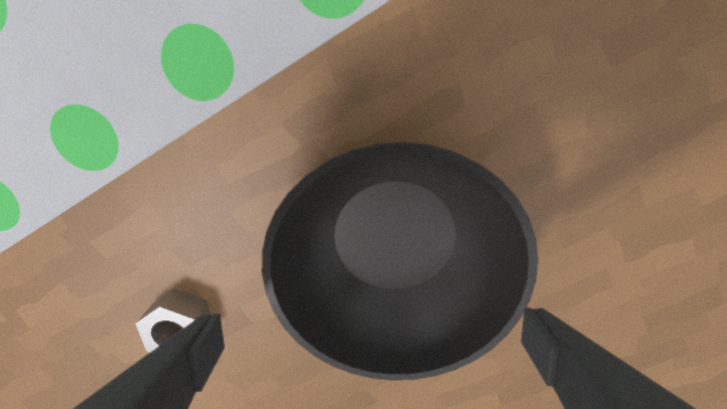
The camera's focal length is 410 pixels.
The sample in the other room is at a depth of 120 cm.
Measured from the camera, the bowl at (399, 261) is 16.7 cm away.
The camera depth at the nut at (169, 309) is 16.9 cm.
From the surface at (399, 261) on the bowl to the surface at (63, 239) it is 14.3 cm.
